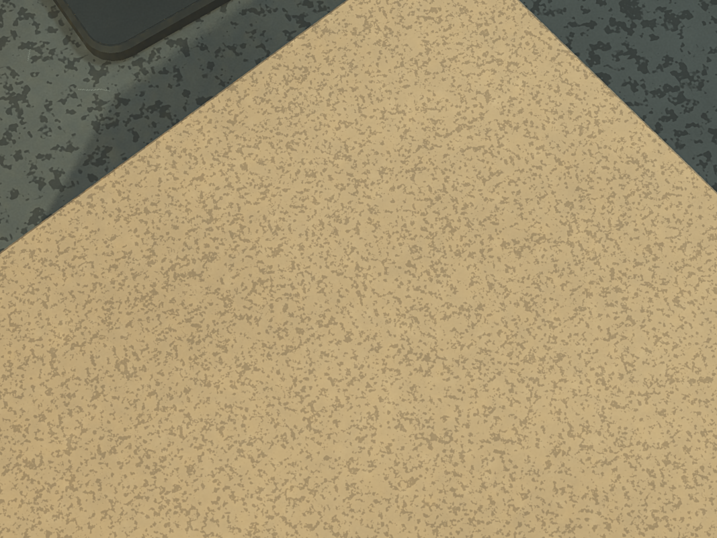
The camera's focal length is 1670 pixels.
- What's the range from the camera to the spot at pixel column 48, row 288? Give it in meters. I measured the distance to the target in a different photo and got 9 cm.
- 0.421 meters.
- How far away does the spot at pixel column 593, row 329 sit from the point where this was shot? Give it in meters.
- 0.417 meters.
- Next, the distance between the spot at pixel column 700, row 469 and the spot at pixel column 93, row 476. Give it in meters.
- 0.146 meters.
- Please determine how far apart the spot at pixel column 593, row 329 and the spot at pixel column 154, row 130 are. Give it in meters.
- 0.169 meters.
